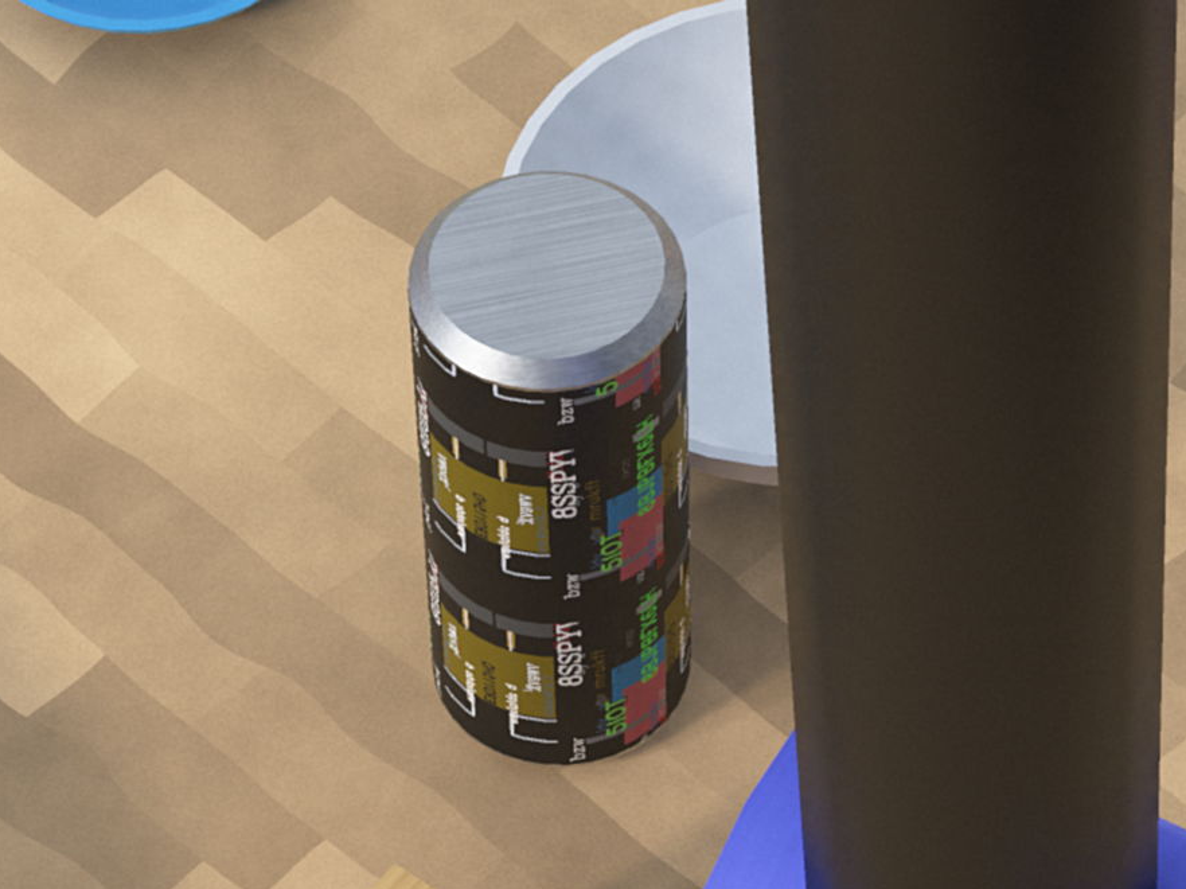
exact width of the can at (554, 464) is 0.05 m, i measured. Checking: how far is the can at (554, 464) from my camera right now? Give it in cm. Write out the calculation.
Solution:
Actual size ≈ 5.0 cm (from the question)
Endpoints: (419, 471), (687, 467)
Size in pixels = √((687 − 419)² + (471 − 467)²) = 268 px
Focal length ≈ 6730 px
Depth = focal length × actual size / size in pixels = 6730 × 5.0 / 268 = 125.6 cm
